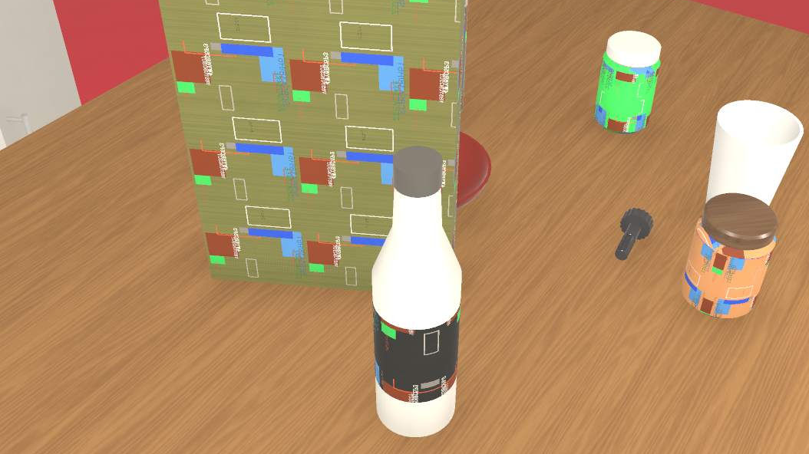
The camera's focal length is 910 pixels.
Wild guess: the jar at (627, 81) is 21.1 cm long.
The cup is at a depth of 79.8 cm.
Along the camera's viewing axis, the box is 66 cm out.
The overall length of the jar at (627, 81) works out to 10.8 cm.
